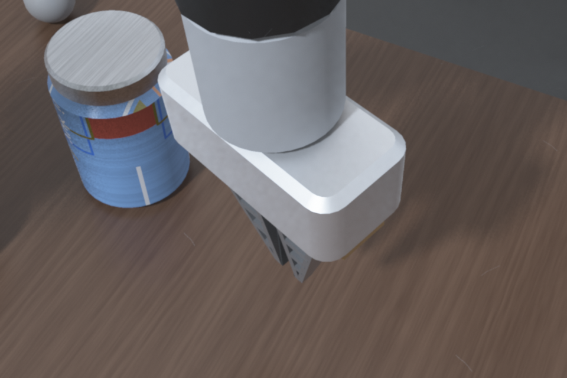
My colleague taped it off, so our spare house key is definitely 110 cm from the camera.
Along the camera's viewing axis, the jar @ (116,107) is 40 cm out.
